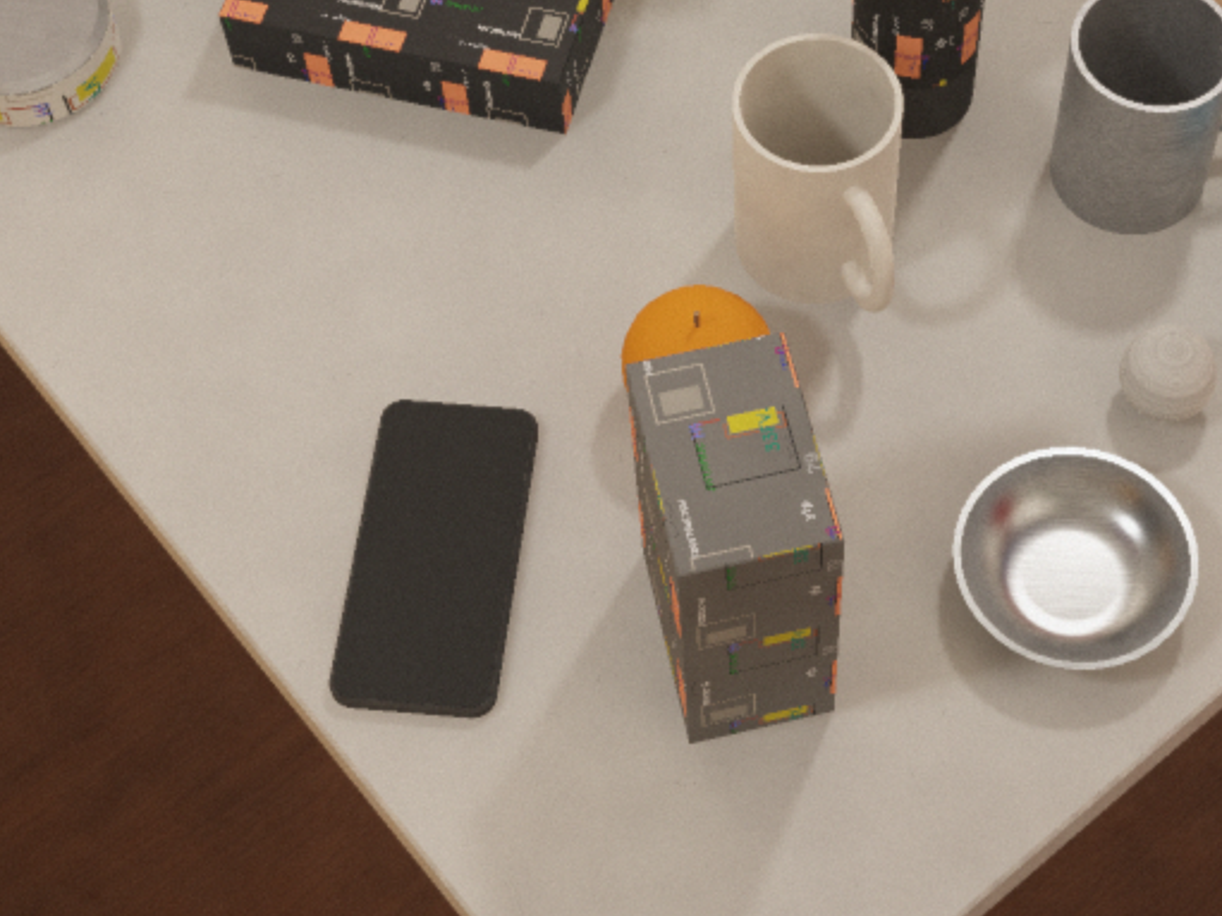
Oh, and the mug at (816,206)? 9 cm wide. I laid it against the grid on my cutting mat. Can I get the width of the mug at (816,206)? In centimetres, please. 9 centimeters
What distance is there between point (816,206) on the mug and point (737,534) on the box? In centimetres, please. 28.2 centimeters
